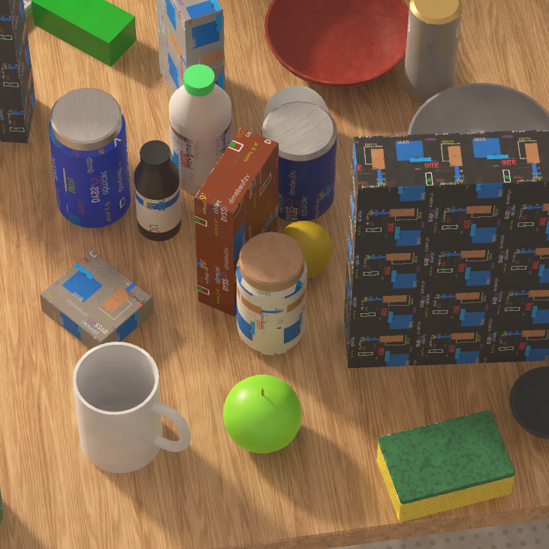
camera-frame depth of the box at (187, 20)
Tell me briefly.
That's 2.33 metres.
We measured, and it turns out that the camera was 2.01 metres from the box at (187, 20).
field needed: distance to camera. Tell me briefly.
I'll go with the given 2.01 metres.
